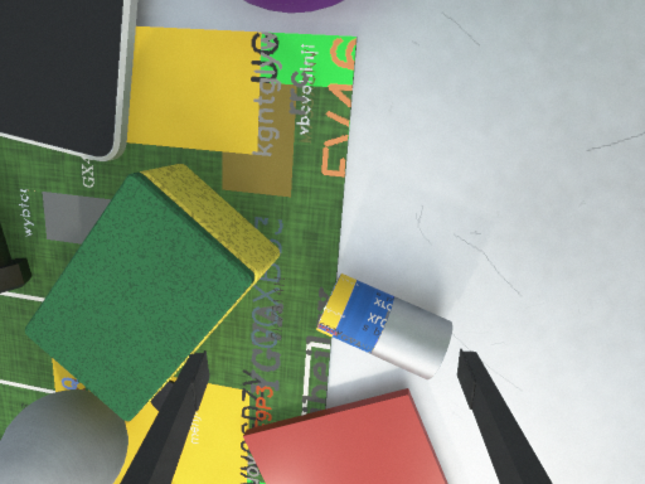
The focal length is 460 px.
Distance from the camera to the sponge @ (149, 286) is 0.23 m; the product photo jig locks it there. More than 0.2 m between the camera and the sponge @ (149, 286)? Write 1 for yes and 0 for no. 1
